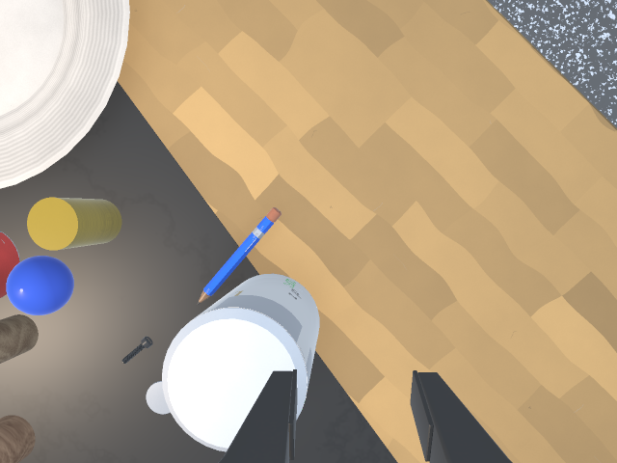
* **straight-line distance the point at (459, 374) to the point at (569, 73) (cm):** 110.3
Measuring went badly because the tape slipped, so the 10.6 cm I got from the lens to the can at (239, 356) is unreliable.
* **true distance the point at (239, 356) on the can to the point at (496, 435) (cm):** 21.4
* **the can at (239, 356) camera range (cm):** 21.3
